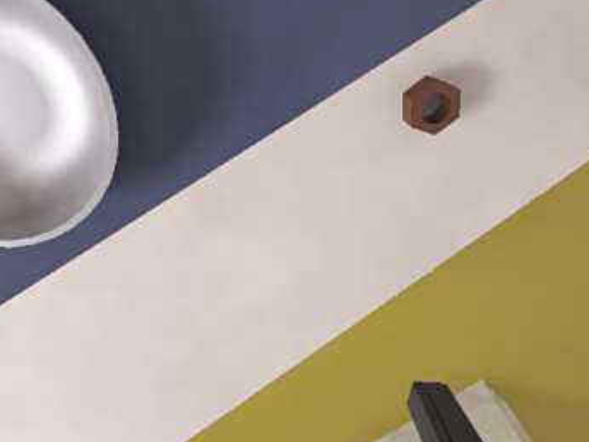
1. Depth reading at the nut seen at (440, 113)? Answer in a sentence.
The z-distance from the camera to the nut seen at (440, 113) is 0.204 m.
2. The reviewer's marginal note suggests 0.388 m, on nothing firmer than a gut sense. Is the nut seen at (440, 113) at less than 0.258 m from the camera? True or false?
True.
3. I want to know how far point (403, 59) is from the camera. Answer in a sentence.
The depth of point (403, 59) is 0.196 m.
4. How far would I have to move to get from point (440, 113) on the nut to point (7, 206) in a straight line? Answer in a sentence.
Between point (440, 113) on the nut and point (7, 206), the distance is 0.183 m.
